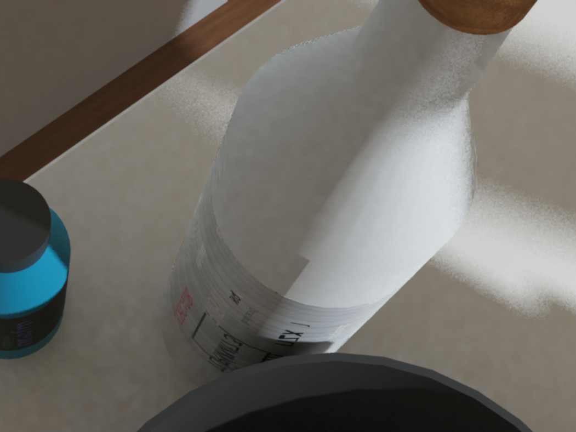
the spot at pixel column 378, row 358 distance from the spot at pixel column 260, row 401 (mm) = 62
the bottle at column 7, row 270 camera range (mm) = 406
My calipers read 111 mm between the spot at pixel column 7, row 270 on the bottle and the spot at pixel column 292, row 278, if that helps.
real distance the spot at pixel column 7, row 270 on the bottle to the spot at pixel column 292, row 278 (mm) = 111
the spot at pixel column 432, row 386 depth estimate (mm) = 412
